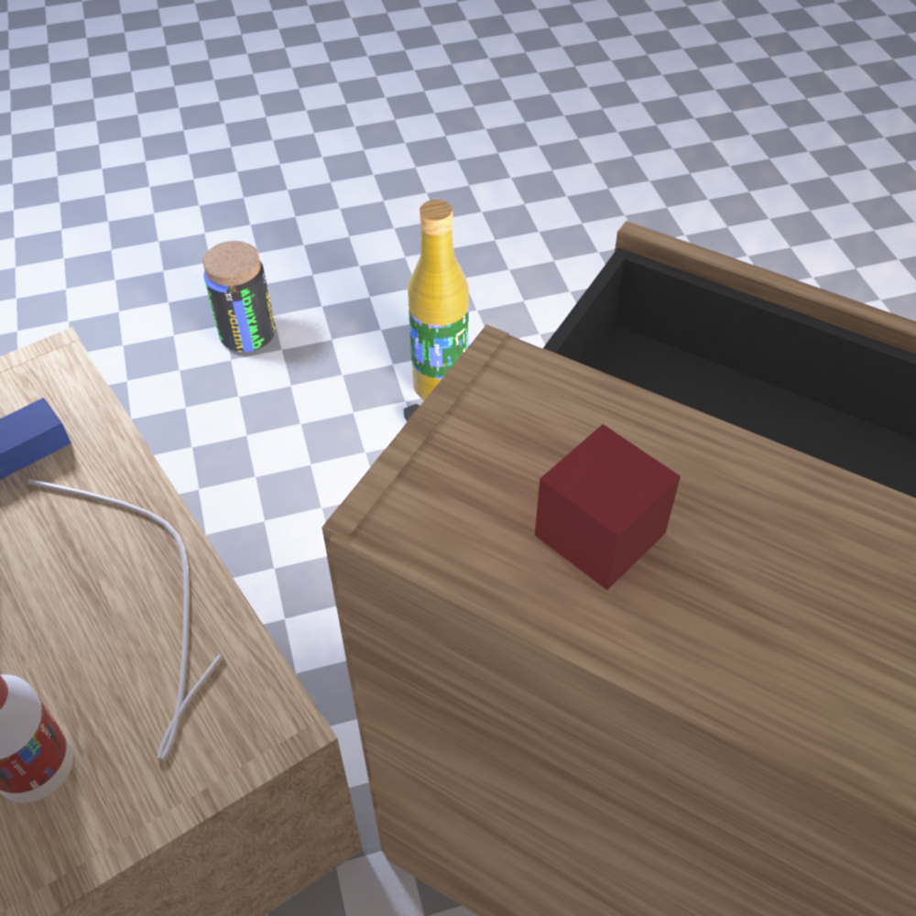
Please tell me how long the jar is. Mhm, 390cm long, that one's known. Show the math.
390cm can't be right, so I'll go by the picture.
Depth ~ 112.3 cm
Opposite edges: (225, 241), (253, 350)
Span in pixels = sqrt((253 - 225)**2 + (350 - 241)**2) = 113 px
Focal length ~ 1050 px
Real span = depth * span in pixels / focal length = 112.3 * 113 / 1050 = 12.1 cm
